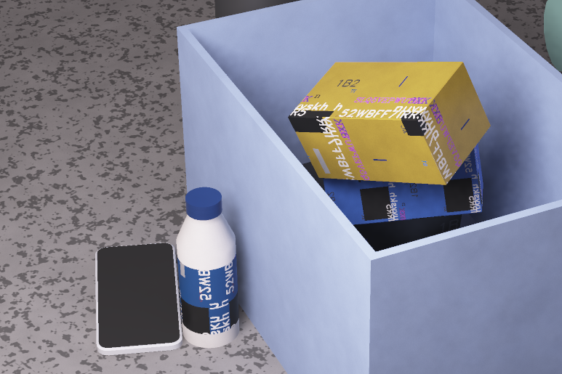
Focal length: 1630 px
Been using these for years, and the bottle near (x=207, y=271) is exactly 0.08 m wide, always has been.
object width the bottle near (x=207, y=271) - 0.08 m
